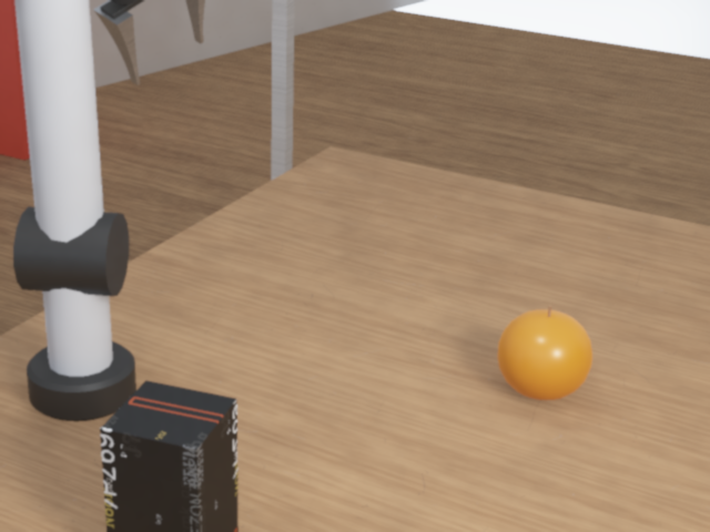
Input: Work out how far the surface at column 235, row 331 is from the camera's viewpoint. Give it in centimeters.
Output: 116.2 centimetres
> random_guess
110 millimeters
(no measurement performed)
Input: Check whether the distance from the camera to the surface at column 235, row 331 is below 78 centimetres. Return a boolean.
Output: false
